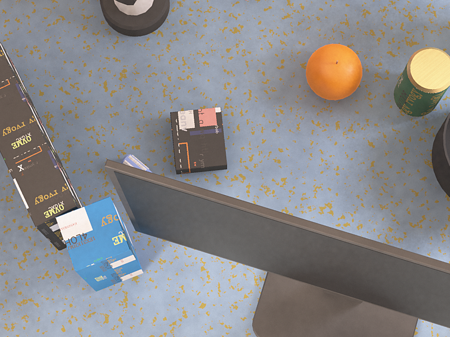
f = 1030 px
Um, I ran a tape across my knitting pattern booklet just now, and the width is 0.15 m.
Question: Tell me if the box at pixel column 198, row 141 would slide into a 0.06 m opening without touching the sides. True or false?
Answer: False

